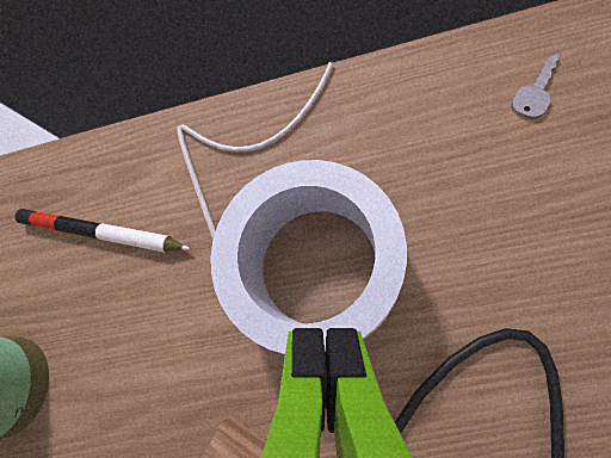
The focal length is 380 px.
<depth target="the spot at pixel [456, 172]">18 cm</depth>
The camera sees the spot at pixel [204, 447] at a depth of 16.9 cm.
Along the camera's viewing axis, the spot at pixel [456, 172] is 18 cm out.
